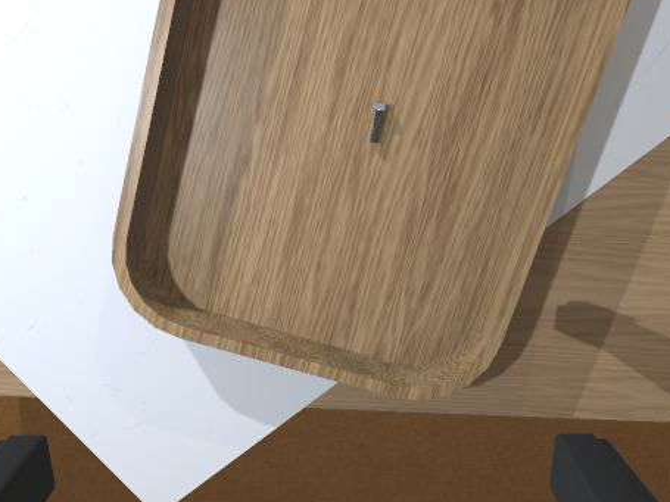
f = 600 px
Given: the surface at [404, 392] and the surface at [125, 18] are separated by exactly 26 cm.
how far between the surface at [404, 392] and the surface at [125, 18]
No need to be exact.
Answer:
26 cm
